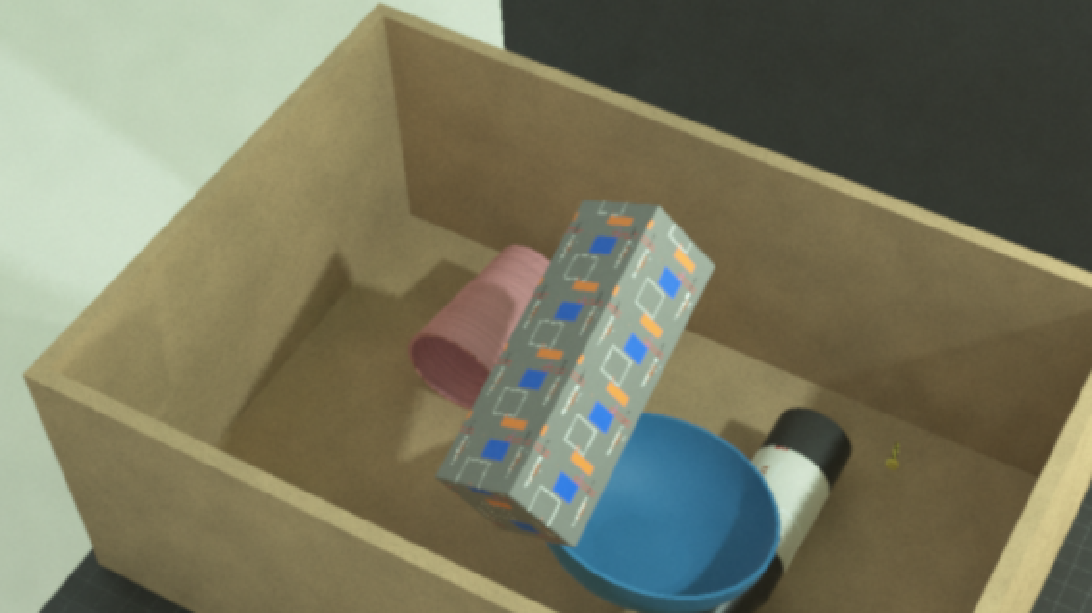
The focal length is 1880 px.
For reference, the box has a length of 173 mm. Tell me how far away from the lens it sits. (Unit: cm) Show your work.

Actual span ≈ 17.3 cm (as stated)
Endpoints: (498, 525), (657, 206)
Span in pixels = sqrt((657 - 498)^2 + (525 - 206)^2) = 356 px
Depth = focal length * actual span / span in pixels = 1880 * 17.3 / 356 = 91.4 cm
